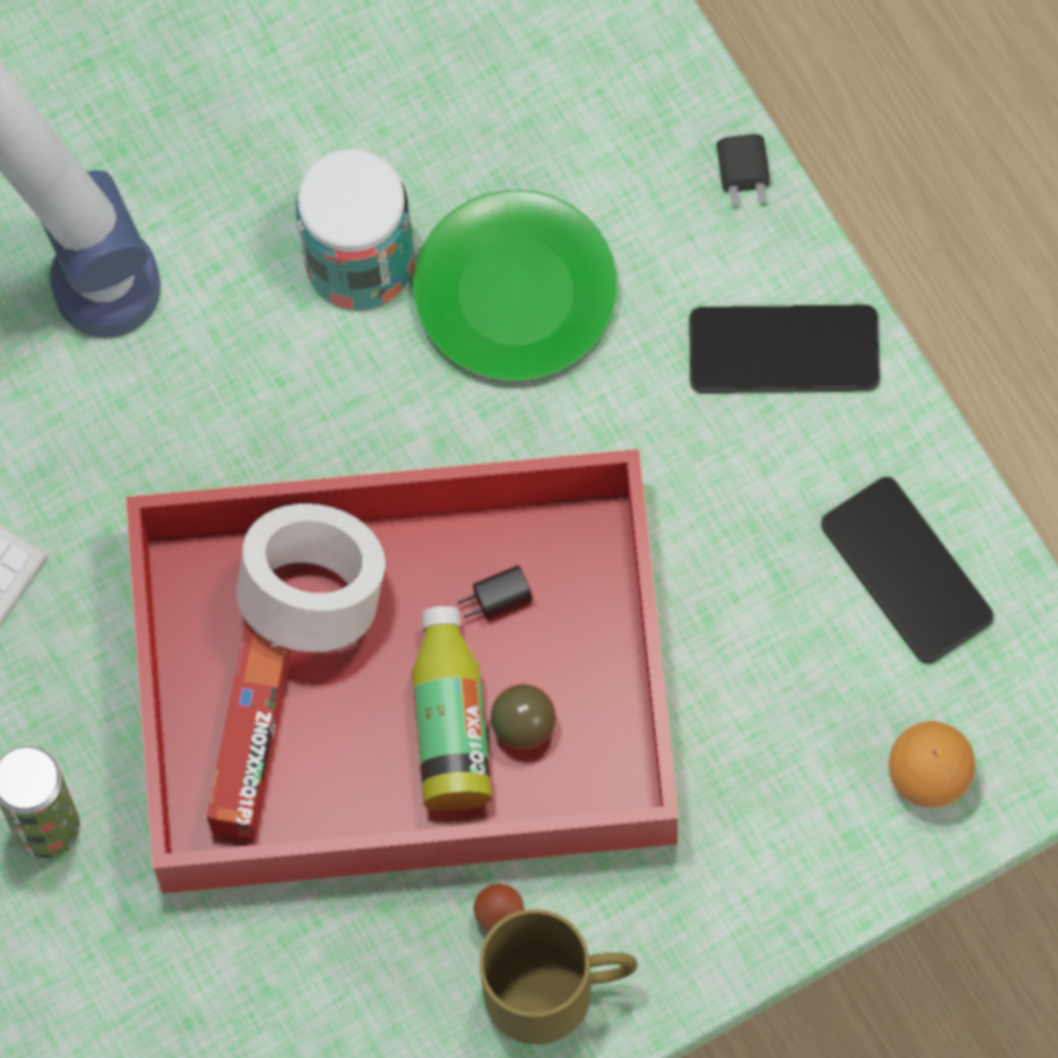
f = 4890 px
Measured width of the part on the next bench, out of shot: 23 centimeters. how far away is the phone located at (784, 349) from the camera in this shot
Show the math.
True span ≈ 7.2 cm
Endpoints: (784, 305), (784, 391)
Apparent span = 391 - 305 = 86 px
Depth = focal length · true span / apparent span = 4890 · 7.2 / 86 = 409.4 cm
